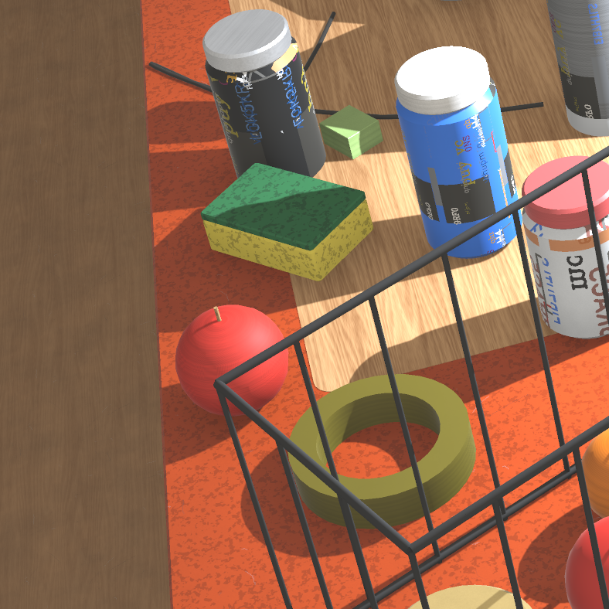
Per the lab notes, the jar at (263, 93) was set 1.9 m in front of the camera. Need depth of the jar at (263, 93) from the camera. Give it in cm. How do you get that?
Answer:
Depth = 190.0 cm (given)
Answer: 190.0 cm
